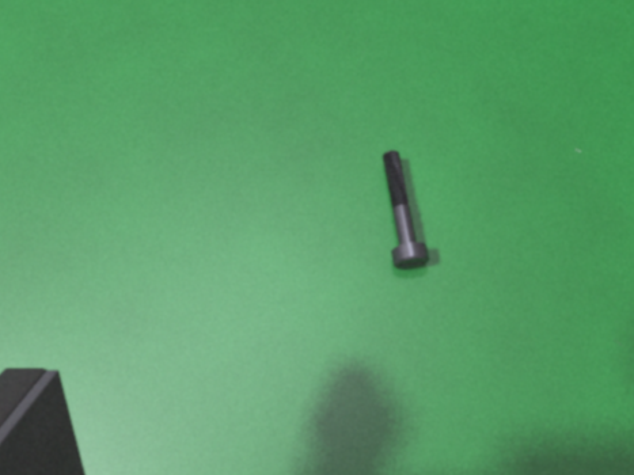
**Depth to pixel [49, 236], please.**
18 cm

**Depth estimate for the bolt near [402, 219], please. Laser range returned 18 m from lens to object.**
I think there's been a mix-up: it looks like 18 cm, not 18 m.

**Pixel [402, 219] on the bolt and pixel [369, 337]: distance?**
4 cm

